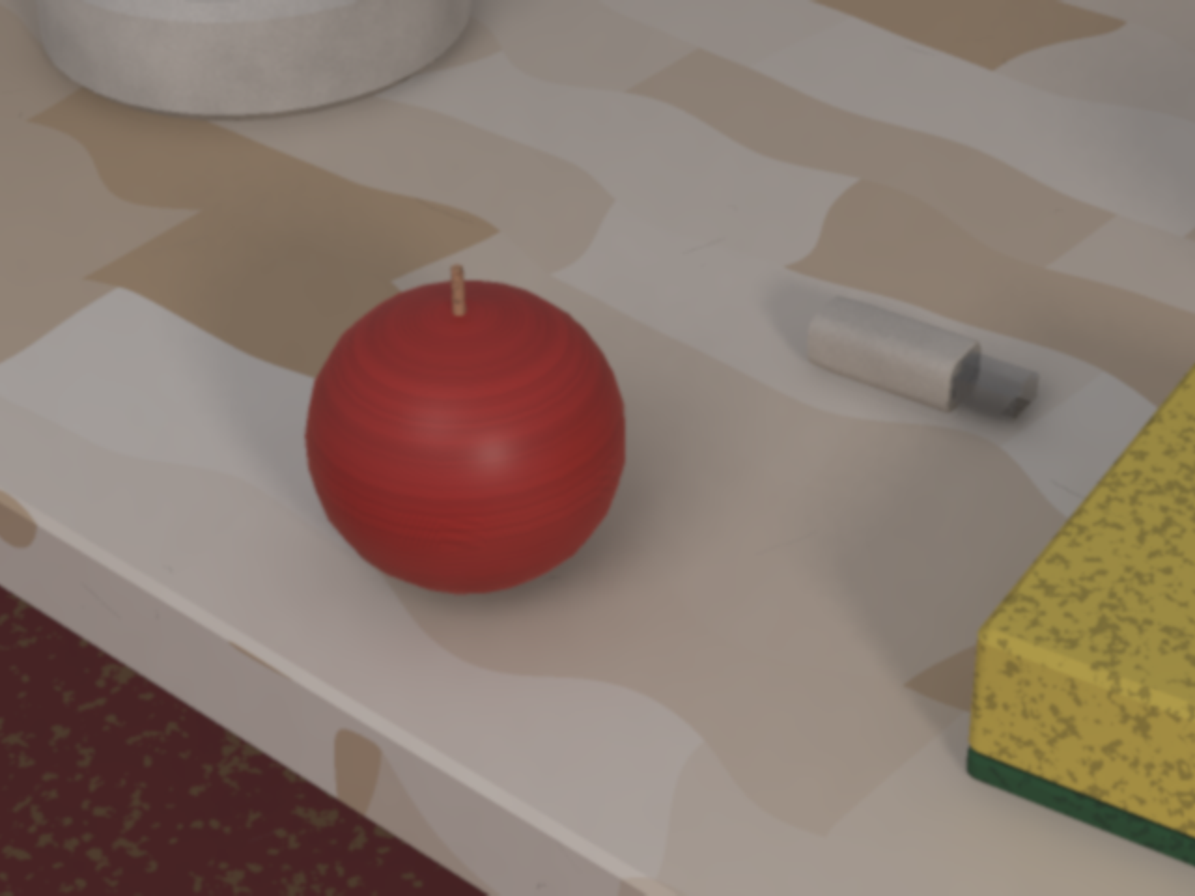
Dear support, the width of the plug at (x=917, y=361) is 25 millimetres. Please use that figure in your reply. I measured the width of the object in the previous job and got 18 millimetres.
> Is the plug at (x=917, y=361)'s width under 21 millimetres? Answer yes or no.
No.
